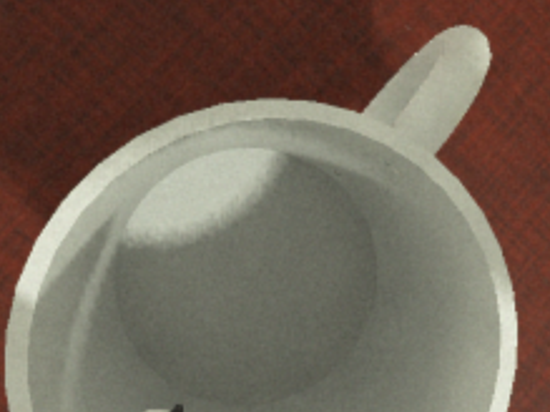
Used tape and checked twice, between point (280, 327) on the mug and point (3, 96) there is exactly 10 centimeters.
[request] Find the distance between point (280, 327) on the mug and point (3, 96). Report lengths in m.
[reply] 0.1 m
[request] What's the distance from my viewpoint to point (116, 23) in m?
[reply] 0.225 m
